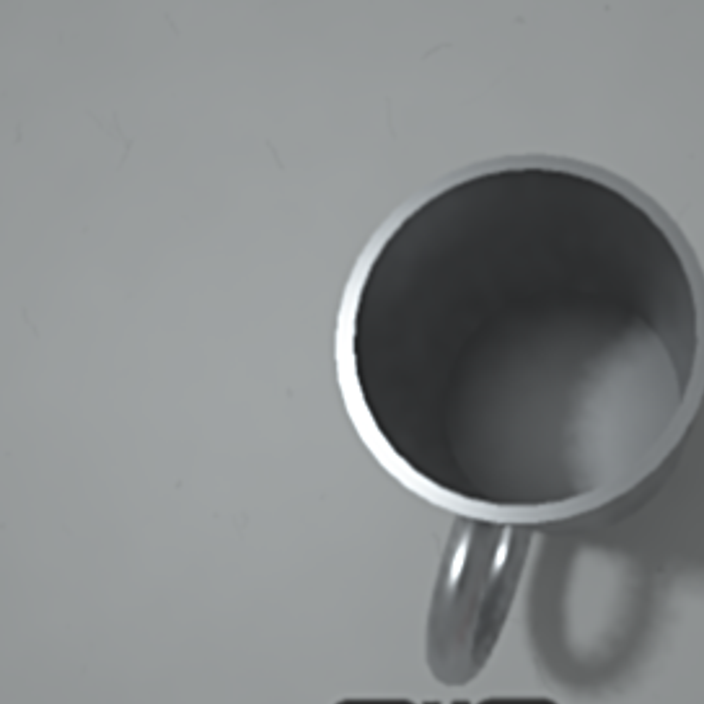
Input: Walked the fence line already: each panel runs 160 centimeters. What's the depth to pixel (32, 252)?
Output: It's 31.9 centimeters away.
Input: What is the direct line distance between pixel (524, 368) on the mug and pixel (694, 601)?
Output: Around 7.8 centimeters.
